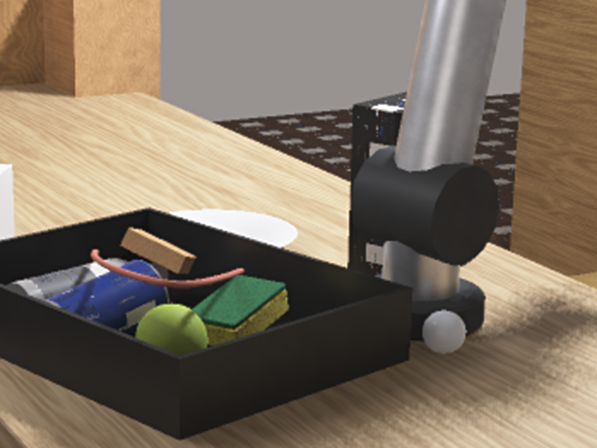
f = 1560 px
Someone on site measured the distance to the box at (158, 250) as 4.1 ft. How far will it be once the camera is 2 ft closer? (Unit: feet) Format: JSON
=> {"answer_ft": 2.1}
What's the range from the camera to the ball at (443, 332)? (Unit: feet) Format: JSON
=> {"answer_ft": 3.9}
